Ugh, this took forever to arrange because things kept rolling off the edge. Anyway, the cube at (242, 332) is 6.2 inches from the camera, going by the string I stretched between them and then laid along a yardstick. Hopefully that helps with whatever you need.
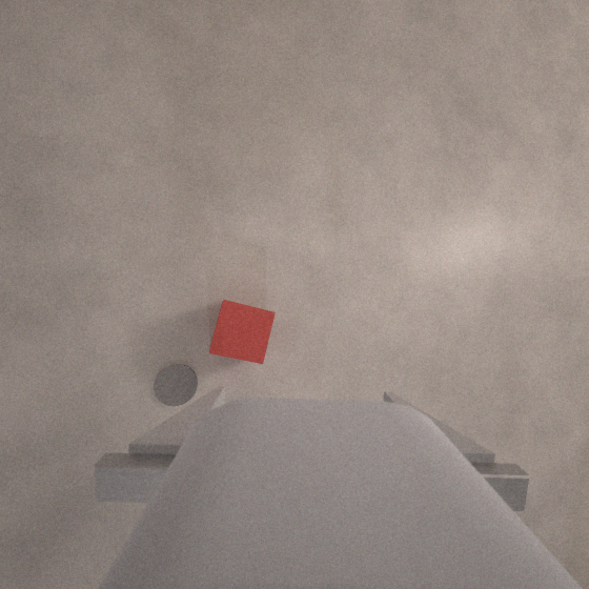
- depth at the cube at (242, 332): 6.2 inches
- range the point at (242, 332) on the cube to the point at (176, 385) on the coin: 2.2 inches
